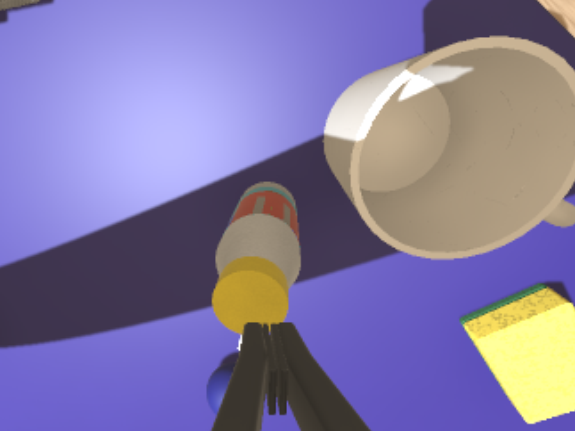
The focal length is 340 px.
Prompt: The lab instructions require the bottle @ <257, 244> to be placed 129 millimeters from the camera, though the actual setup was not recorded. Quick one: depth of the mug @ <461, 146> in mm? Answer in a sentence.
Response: The range from the camera to the mug @ <461, 146> is 213 millimeters.

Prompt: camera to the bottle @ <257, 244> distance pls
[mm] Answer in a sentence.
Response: The camera sees the bottle @ <257, 244> at a depth of 145 millimeters.

